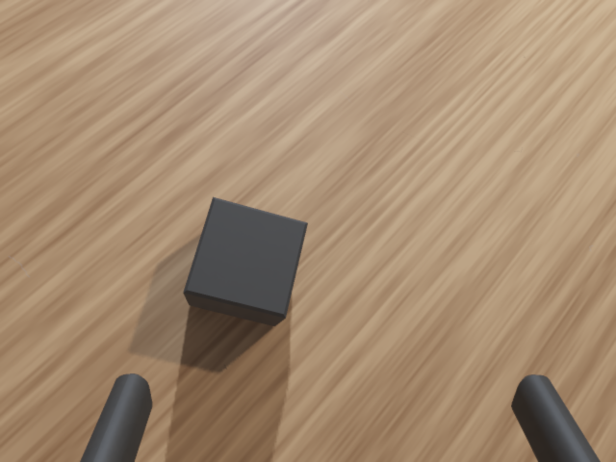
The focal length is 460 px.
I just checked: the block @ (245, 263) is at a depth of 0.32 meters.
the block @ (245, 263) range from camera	0.32 meters
